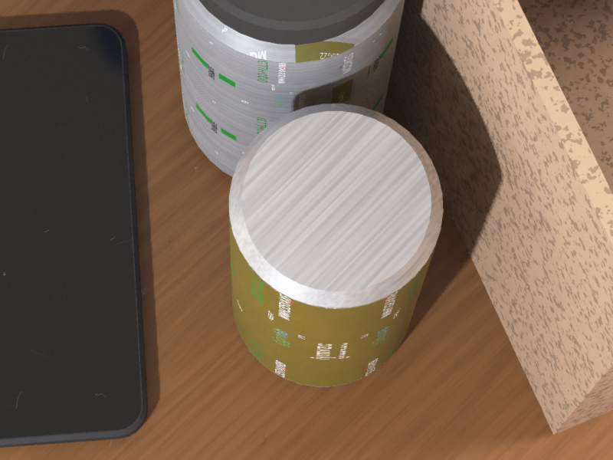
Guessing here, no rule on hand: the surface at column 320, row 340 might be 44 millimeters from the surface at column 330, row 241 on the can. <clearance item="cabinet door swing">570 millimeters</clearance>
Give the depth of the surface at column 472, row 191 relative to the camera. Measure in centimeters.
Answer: It's 65.5 centimetres away.
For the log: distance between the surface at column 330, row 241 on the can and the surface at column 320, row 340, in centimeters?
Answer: Just about 5.1 centimetres.
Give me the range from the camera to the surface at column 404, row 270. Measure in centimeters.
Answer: Somewhere near 56.9 centimetres.
